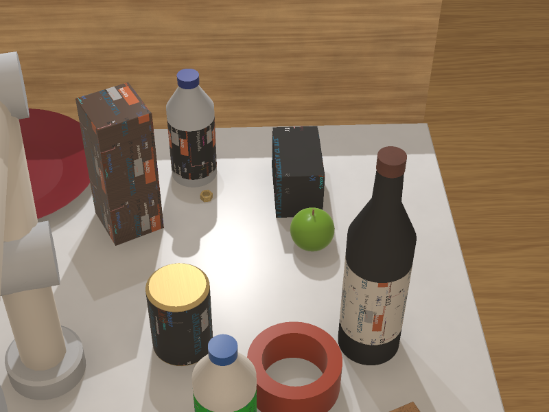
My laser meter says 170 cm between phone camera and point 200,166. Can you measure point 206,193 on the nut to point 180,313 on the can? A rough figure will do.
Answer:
I get 42 cm.
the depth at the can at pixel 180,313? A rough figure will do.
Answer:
134 cm from the camera.
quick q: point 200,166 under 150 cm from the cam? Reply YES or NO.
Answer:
NO
